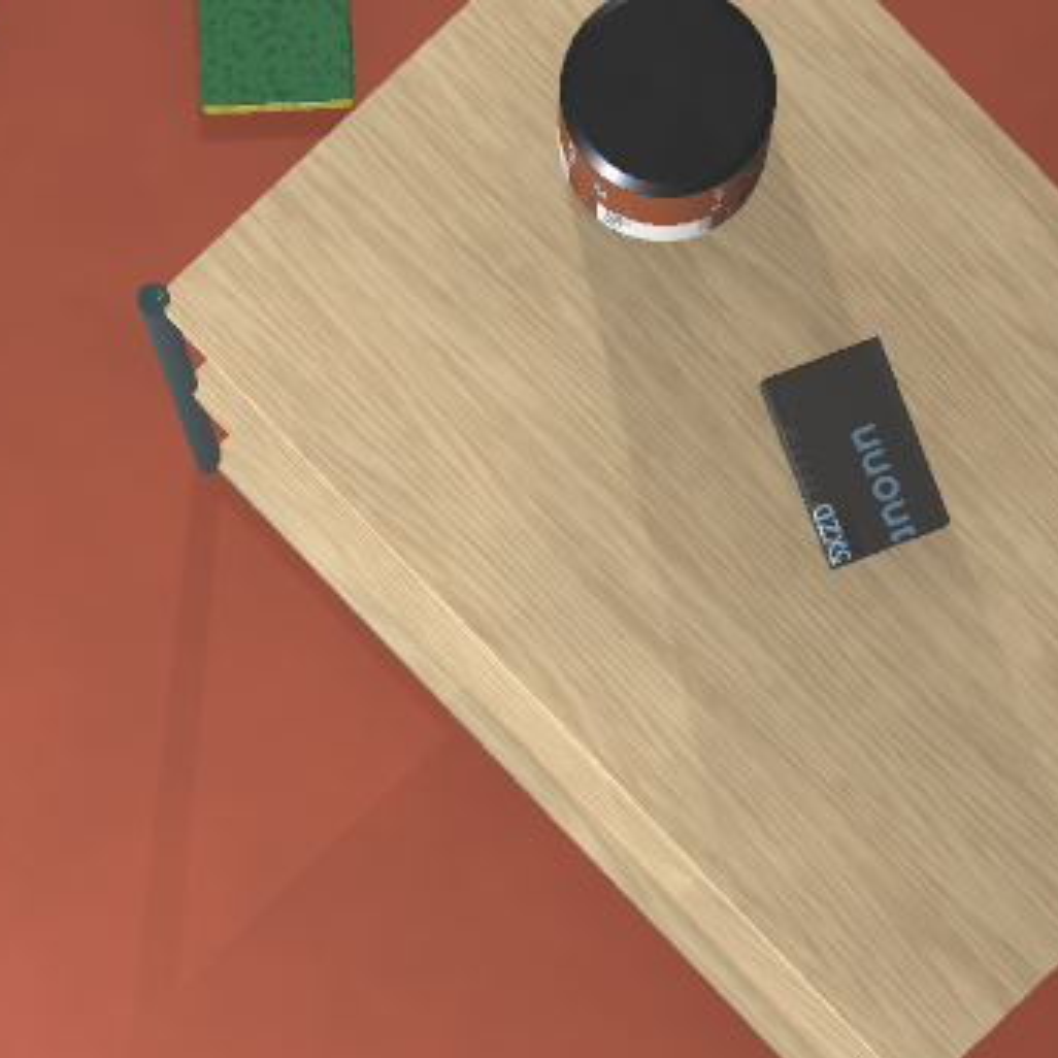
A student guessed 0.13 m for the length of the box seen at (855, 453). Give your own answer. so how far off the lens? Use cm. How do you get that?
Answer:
Real size ~ 6.9 cm
Edge pixels: (818, 361), (890, 545)
Size in the image = sqrt((890 - 818)**2 + (545 - 361)**2) = 198 px
Focal length ~ 7910 px
Distance from the camera = focal length * real size / size in the image = 7910 * 6.9 / 198 = 275.7 cm
